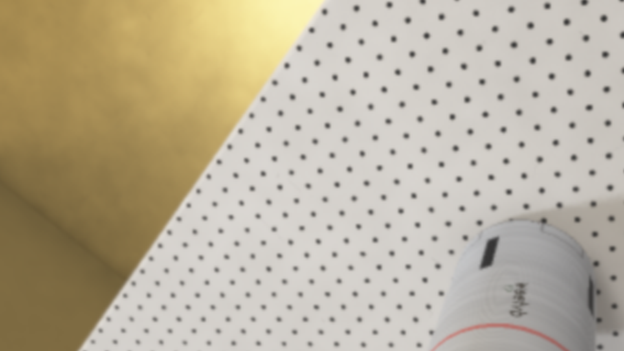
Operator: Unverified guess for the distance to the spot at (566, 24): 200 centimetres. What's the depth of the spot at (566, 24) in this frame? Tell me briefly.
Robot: Maybe 27.5 centimetres.
